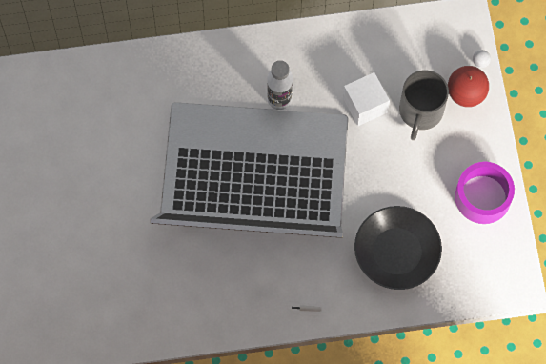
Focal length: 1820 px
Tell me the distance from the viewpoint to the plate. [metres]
3.04 m.
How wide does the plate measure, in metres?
0.14 m
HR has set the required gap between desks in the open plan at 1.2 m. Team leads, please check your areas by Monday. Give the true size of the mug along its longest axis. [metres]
It measures roughly 0.12 m.
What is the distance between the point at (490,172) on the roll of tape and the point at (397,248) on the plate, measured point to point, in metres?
They're about 0.2 m apart.
